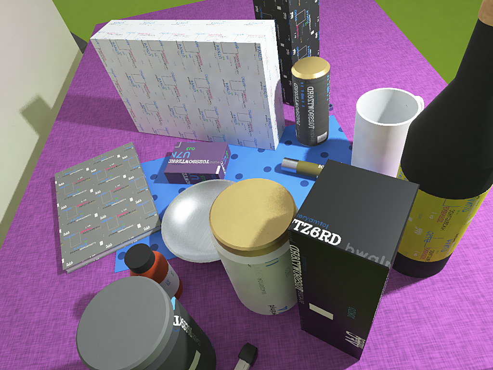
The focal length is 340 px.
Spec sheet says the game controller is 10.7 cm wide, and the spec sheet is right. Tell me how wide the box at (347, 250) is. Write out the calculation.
Depth: about 21.7 cm
Opposite edges: (288, 238), (390, 272)
Span in the image = sqrt((390 - 288)^2 + (272 - 238)^2) = 108 px
True span = depth * span in the image / focal length = 21.7 * 108 / 340 = 6.9 cm
